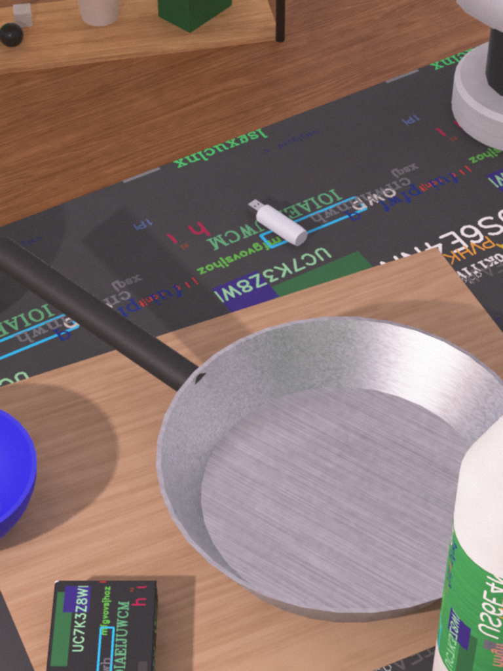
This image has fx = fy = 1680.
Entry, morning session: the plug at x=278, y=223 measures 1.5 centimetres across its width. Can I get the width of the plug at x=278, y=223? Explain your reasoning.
True size: about 1.5 cm (your figure)
There's nothing to calculate: the width is 1.5 cm.
